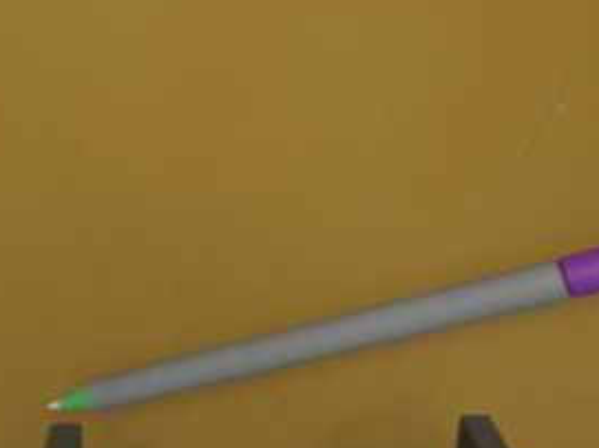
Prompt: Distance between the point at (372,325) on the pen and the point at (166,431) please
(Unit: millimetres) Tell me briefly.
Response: Straight line: 76mm.

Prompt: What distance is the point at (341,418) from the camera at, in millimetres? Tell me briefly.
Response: The depth is 203mm.

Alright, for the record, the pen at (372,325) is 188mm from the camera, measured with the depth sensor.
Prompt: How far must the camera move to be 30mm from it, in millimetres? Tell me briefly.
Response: That comes to 158mm.

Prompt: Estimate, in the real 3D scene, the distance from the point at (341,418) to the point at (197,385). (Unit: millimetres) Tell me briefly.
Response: 44mm

